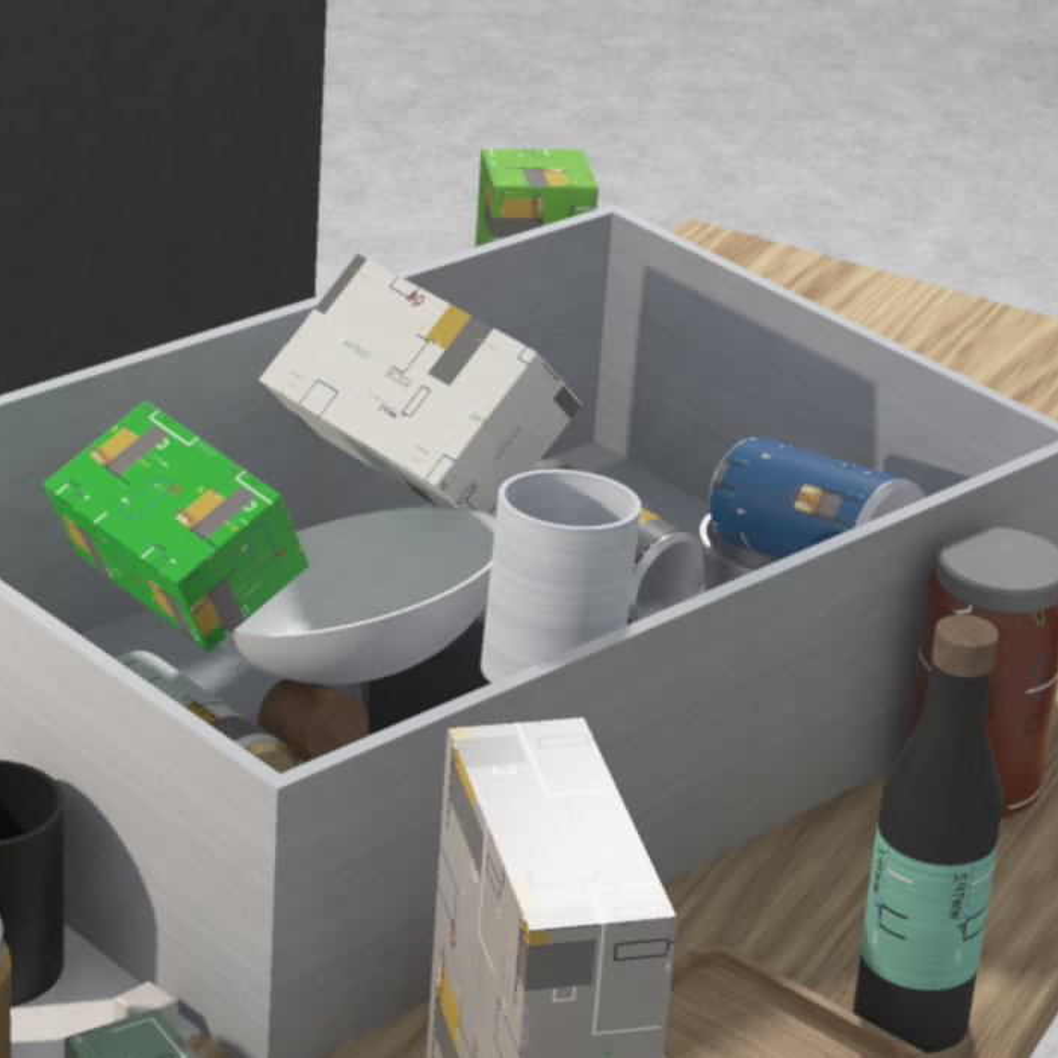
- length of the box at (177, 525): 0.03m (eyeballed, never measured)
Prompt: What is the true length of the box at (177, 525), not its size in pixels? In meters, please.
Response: 0.13

